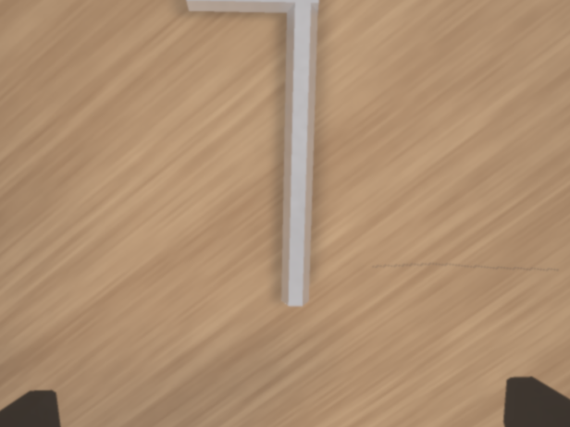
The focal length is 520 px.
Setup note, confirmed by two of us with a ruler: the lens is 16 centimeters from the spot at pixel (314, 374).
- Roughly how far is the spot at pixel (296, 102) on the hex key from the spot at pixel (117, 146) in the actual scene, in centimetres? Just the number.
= 5.2
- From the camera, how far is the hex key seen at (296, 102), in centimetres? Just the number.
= 13.5
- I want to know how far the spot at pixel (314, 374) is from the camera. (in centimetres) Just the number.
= 16
